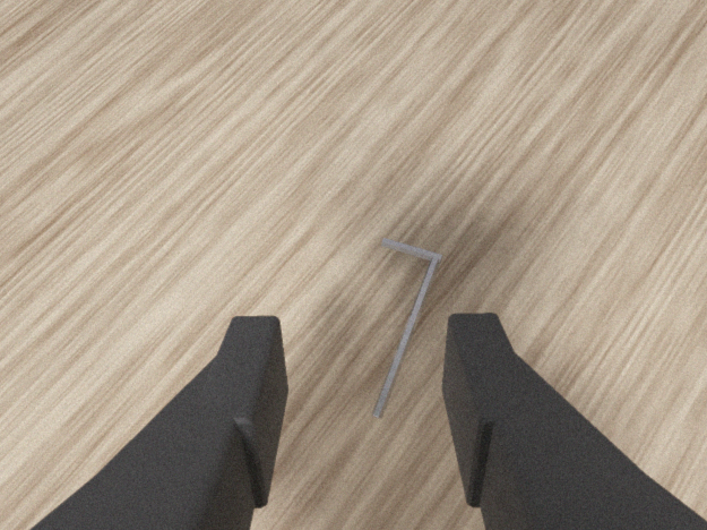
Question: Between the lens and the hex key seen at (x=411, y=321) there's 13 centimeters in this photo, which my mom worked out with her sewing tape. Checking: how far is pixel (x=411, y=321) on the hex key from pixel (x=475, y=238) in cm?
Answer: 3.4 cm

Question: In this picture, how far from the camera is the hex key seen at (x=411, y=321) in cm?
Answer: 13 cm

